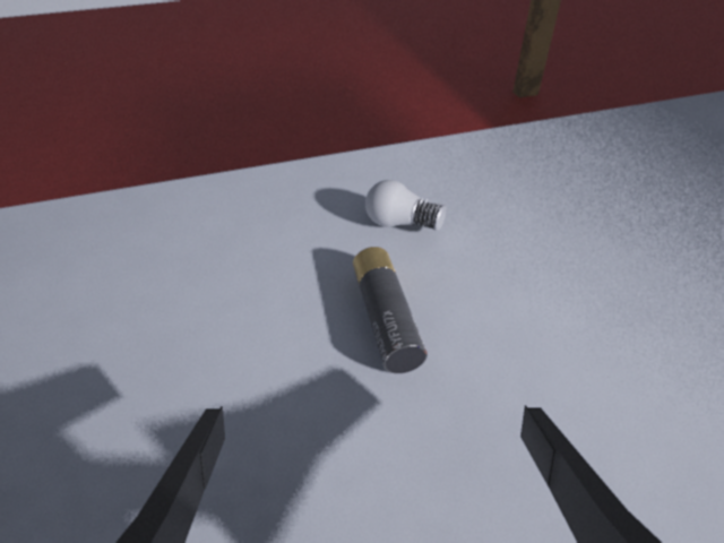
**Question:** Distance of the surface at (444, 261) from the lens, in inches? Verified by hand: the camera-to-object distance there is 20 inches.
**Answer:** It's 20 inches.

